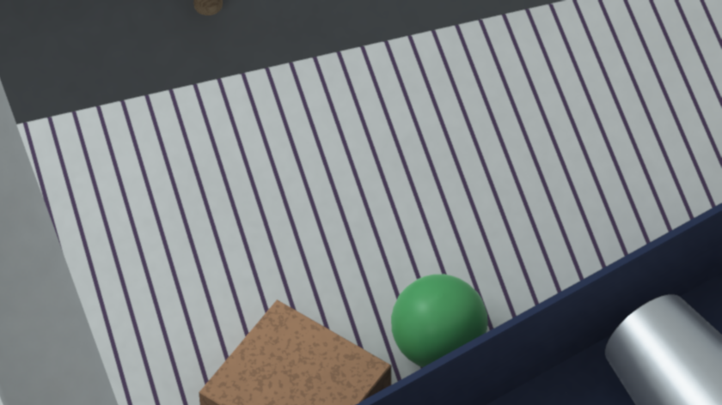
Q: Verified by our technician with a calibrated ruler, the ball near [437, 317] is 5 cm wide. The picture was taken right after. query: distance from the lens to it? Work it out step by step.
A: Real size = 5.0 cm, as given
Edge pixels: (393, 338), (476, 292)
Size in pixels = sqrt((476 - 393)^2 + (338 - 292)^2) = 95 px
Focal length: about 2950 px
Distance = focal length * real size / size in pixels = 2950 * 5.0 / 95 = 155.3 cm
